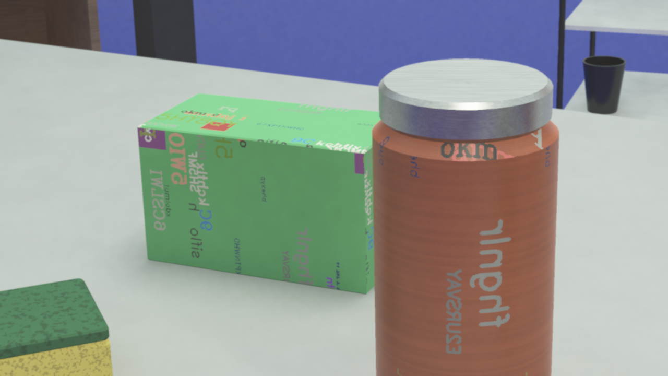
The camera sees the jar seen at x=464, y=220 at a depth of 491 millimeters.
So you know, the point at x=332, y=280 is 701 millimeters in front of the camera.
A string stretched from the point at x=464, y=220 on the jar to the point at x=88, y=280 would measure 293 millimeters.
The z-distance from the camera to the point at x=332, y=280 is 701 millimeters.
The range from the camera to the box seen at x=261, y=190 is 701 millimeters.
